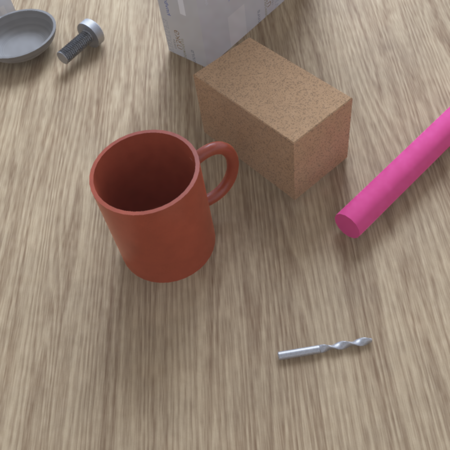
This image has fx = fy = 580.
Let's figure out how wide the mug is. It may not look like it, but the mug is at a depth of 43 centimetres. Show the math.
Depth ≈ 43.0 cm (as stated)
Endpoints: (92, 193), (211, 216)
Apparent span = sqrt((211 - 92)^2 + (216 - 193)^2) = 121 px
Physical span = depth * apparent span / focal length = 43.0 * 121 / 580 = 9.0 cm
